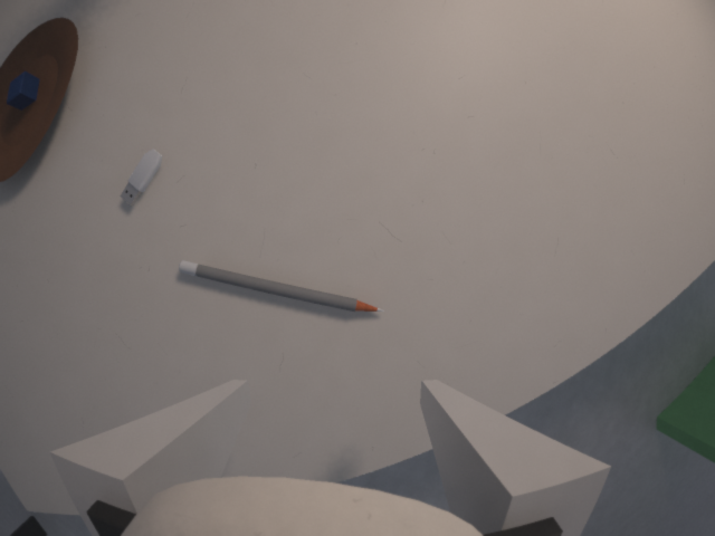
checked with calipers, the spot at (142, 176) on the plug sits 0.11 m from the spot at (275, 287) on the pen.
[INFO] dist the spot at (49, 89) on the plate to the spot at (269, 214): 0.24 m
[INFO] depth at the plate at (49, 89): 0.16 m
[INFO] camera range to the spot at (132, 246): 0.18 m
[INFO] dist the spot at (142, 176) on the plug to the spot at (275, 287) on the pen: 0.11 m
